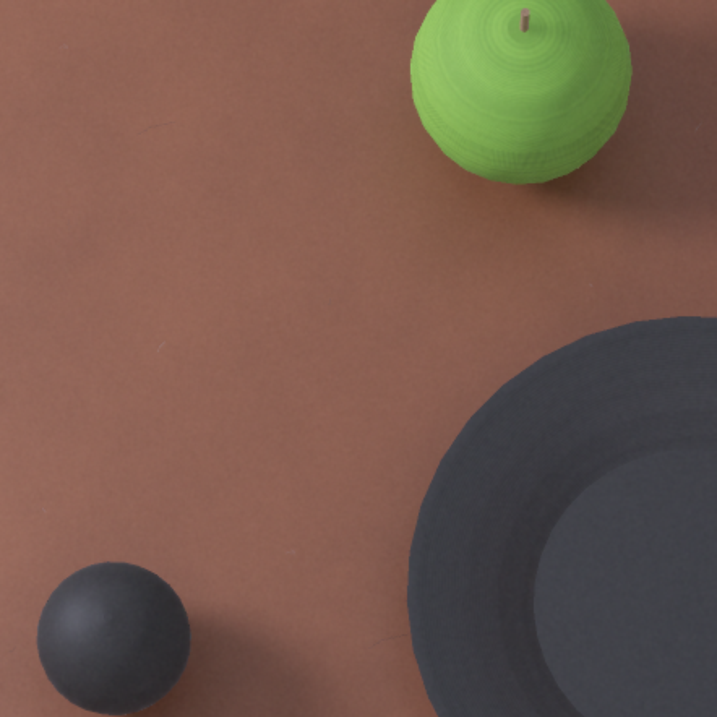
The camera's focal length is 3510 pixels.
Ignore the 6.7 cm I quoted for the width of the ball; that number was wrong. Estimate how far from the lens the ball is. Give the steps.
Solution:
Actual size ≈ 4.2 cm
Endpoints: (38, 638), (190, 638)
Apparent size = 190 - 38 = 152 px
Distance = focal length × actual size / apparent size = 3510 × 4.2 / 152 = 97.0 cm
